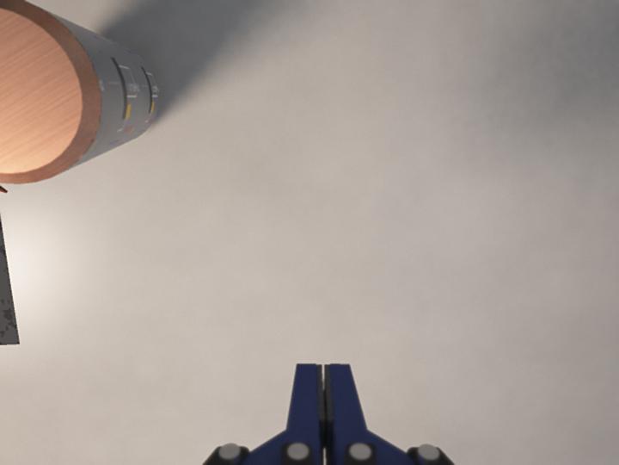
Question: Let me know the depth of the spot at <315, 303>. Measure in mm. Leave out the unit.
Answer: 314

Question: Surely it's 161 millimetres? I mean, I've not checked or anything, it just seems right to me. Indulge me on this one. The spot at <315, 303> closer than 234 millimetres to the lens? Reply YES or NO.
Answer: NO.

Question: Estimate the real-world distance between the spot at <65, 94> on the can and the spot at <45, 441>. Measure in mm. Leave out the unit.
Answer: 271

